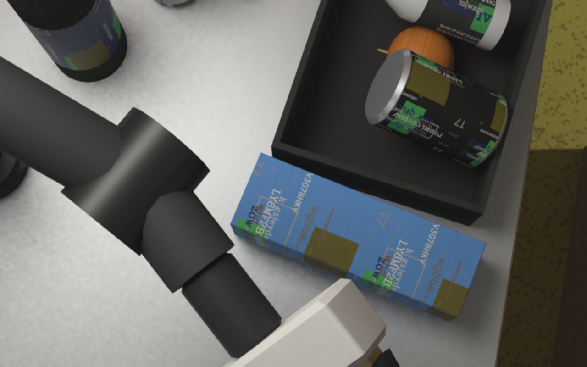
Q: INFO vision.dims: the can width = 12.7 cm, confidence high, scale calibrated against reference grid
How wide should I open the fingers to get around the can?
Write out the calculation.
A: True span = 12.7 cm (your figure)
Answer: 12.7 cm
